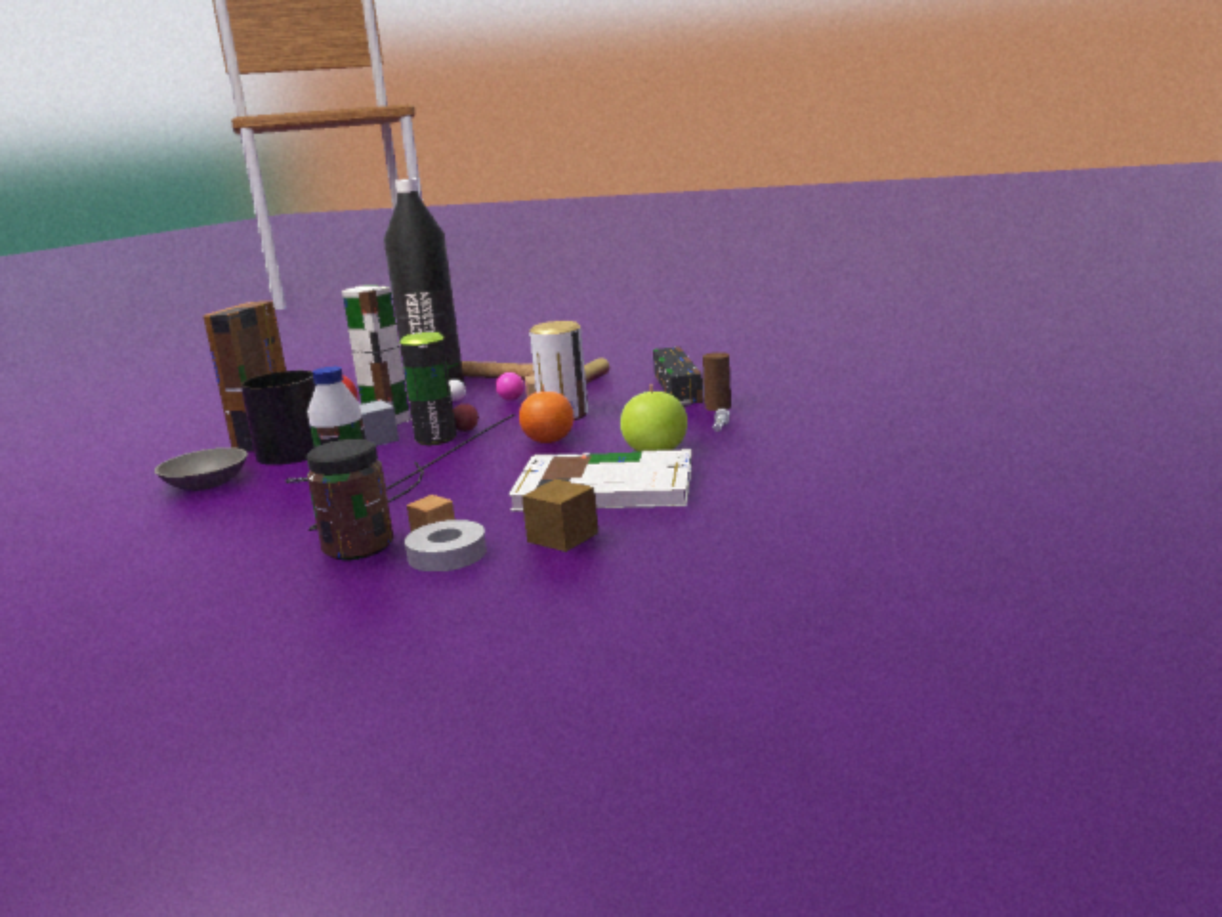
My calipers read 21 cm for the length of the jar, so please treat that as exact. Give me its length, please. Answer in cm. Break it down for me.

Actual size = 21.0 cm (given)
No estimate is needed, so the answer is 21.0 cm.
